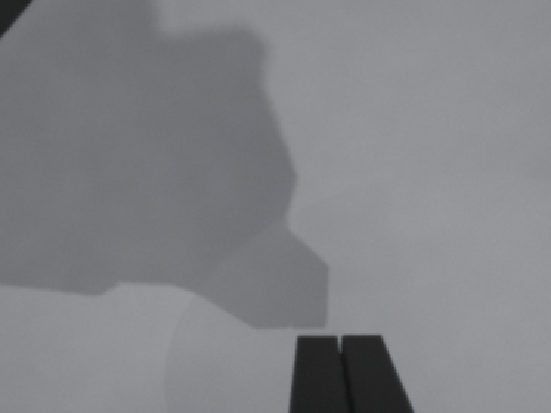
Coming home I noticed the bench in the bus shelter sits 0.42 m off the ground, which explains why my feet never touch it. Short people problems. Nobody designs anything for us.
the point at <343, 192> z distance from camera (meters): 0.09
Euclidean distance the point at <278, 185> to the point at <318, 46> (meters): 0.03
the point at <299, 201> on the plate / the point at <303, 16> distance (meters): 0.04
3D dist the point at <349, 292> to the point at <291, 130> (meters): 0.04
